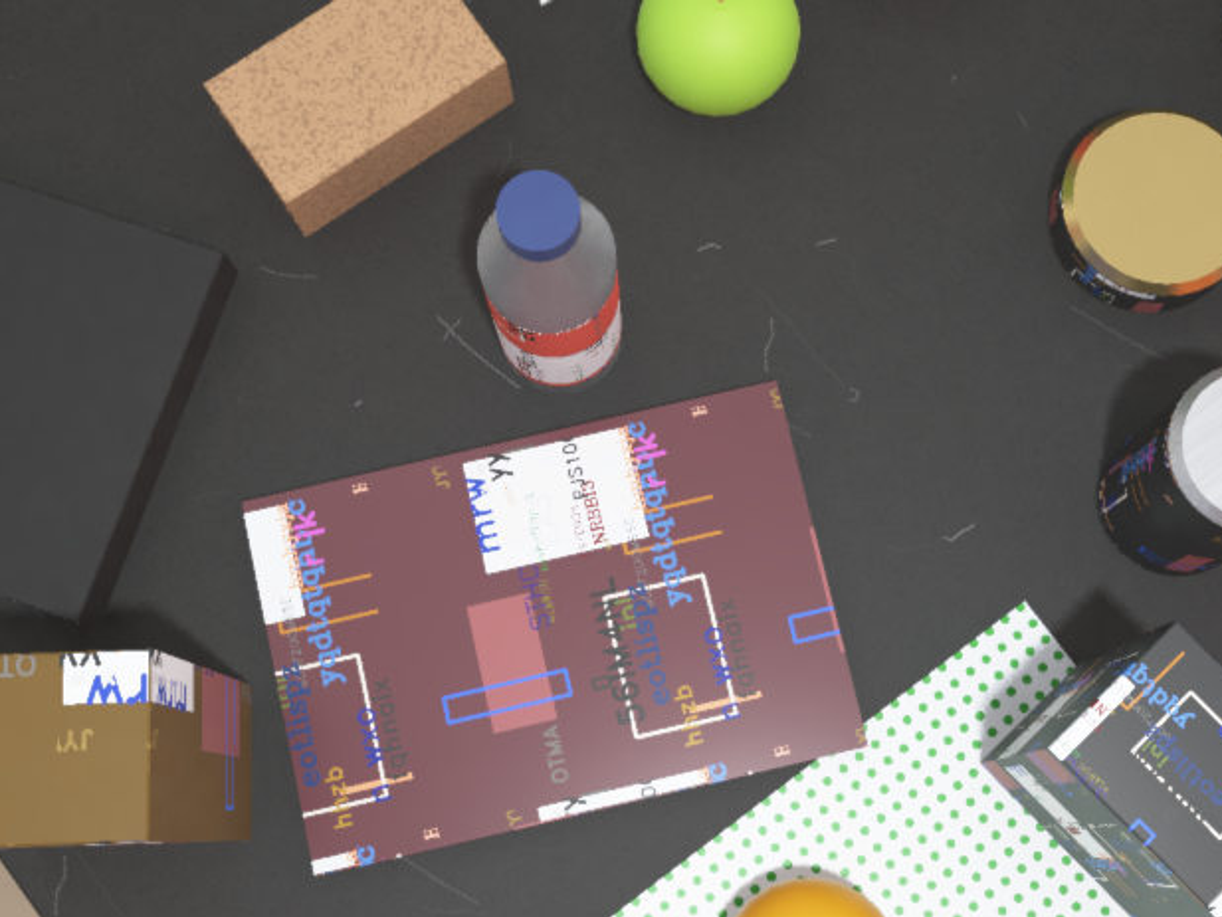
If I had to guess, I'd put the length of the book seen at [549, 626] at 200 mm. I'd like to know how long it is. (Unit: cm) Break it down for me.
Depth ≈ 79.5 cm
Edges: (280, 689), (820, 561)
Span in pixels = √((820 - 280)² + (689 - 561)²) = 555 px
Focal length ≈ 1870 px
Physical span = depth · span in pixels / focal length = 79.5 · 555 / 1870 = 23.6 cm
